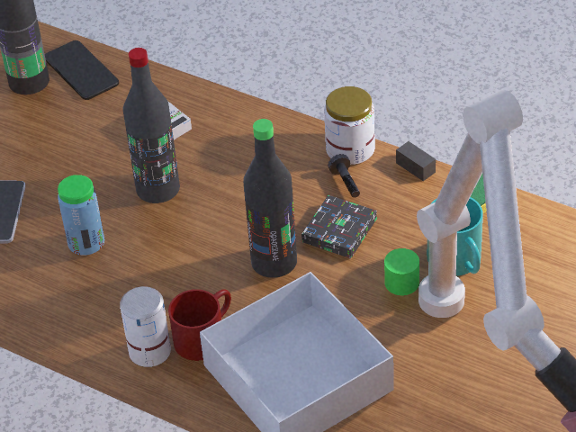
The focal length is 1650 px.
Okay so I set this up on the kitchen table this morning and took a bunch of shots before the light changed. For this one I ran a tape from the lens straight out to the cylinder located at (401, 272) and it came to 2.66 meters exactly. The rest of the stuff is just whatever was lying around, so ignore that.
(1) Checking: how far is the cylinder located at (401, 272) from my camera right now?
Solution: The camera is 2.66 meters from the cylinder located at (401, 272).
